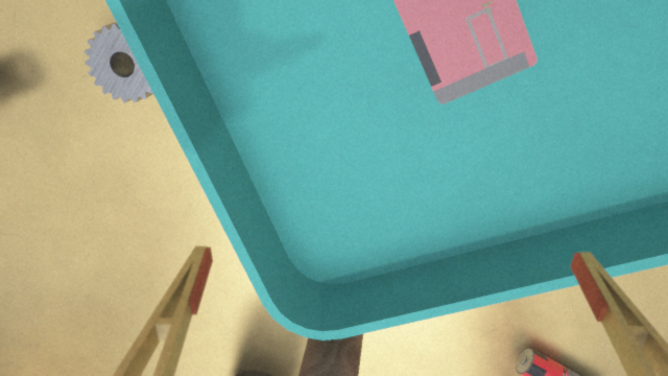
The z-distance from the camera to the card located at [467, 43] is 281 millimetres.
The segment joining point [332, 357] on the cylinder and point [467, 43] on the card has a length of 190 millimetres.
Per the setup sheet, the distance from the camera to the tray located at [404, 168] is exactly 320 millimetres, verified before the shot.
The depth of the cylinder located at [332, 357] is 324 millimetres.
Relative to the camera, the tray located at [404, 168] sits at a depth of 320 millimetres.
